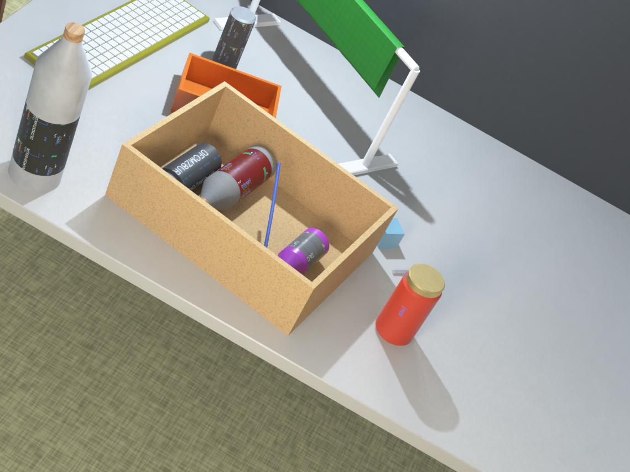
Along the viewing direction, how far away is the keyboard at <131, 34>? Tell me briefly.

Roughly 2.27 m from the viewpoint.

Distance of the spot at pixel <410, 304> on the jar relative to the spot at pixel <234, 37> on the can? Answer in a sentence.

My estimate is 0.71 m.

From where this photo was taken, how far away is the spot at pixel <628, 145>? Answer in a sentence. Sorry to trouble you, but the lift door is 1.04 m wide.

The camera is 2.42 m from the spot at pixel <628, 145>.

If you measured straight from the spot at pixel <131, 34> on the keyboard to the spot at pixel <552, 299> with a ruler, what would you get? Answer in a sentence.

It's about 0.98 m.

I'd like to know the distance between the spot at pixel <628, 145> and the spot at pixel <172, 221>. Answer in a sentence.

I'd say 1.05 m.

